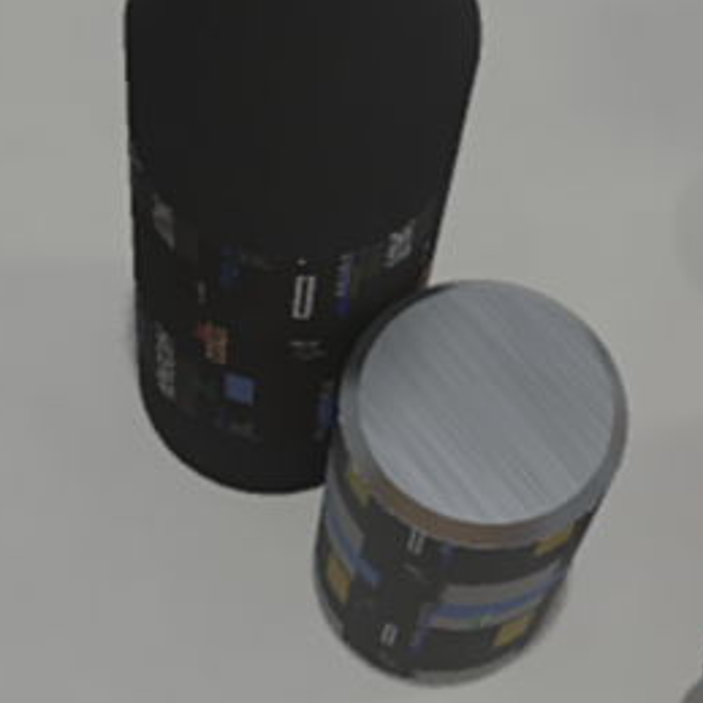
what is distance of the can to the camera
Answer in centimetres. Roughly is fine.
About 51 cm from the camera.
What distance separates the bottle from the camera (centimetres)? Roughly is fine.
It's about 45 cm away.
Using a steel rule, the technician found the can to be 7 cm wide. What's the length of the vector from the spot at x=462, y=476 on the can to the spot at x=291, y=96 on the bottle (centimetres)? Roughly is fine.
12 cm
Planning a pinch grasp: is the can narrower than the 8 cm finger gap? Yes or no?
yes
